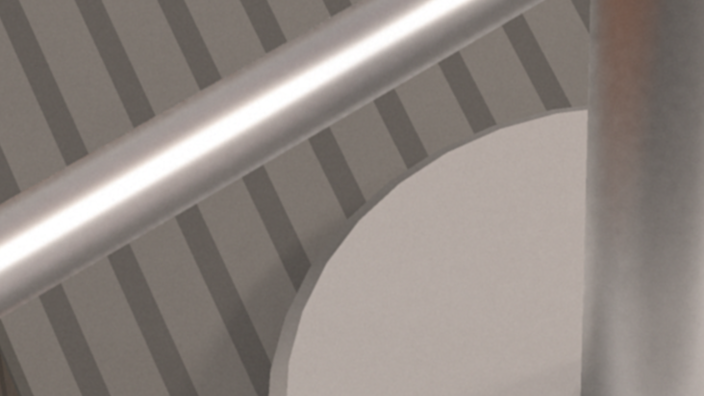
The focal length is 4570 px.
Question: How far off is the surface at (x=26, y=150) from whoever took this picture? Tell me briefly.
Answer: Maybe 75.4 centimeters.

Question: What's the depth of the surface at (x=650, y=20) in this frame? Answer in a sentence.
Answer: The surface at (x=650, y=20) sits about 61.1 centimeters away.

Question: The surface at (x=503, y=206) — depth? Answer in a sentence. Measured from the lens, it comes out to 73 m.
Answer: That 73 m doesn't fit this picture. I'd estimate 72.8 centimeters.

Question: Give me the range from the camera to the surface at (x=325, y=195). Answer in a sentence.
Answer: The surface at (x=325, y=195) sits about 74.7 centimeters away.

